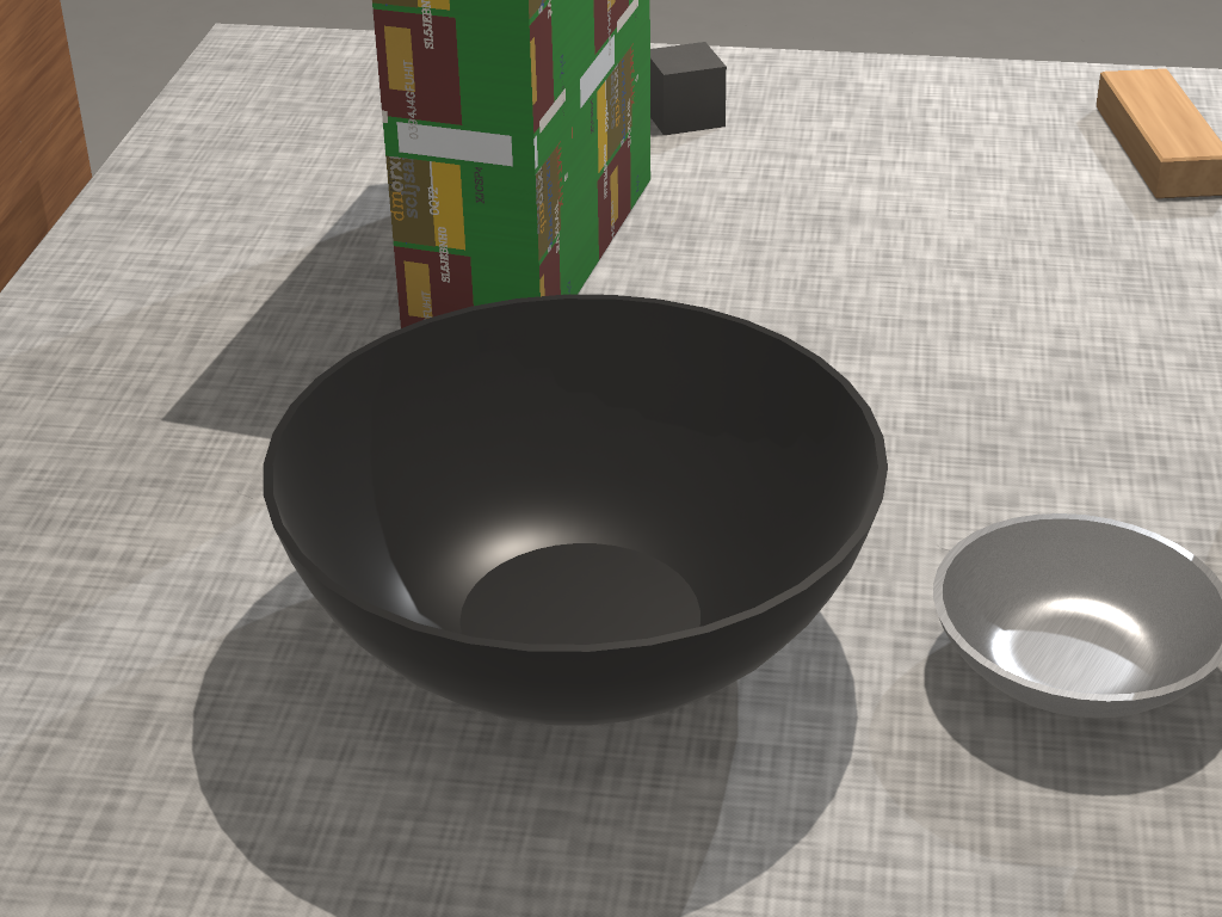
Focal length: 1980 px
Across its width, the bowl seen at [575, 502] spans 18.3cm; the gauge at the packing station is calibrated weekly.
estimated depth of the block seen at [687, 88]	95.8cm
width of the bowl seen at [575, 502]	18.3cm
